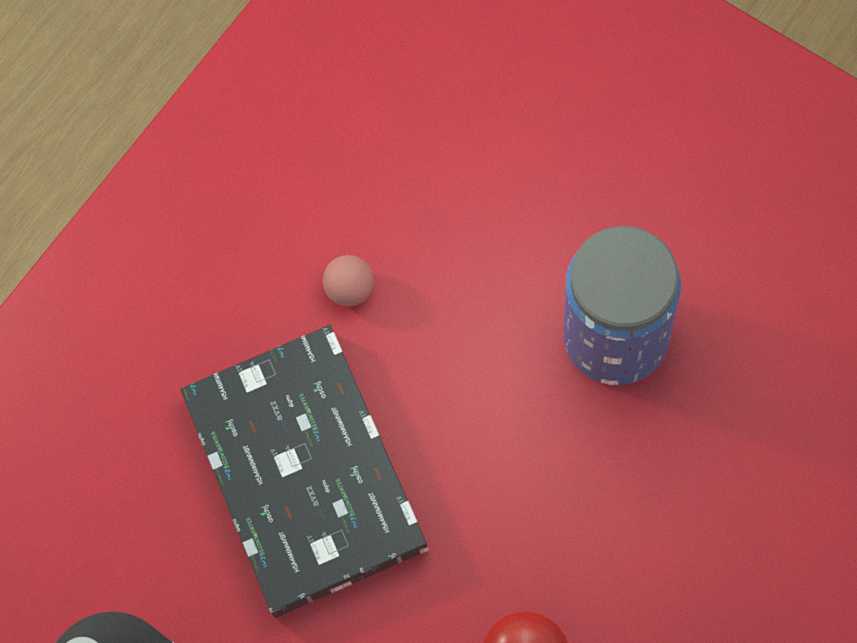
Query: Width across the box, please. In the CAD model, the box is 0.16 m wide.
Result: According to the information above, 0.16 m.
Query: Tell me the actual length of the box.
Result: It's 0.25 m long.
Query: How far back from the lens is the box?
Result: That's 1.76 m.
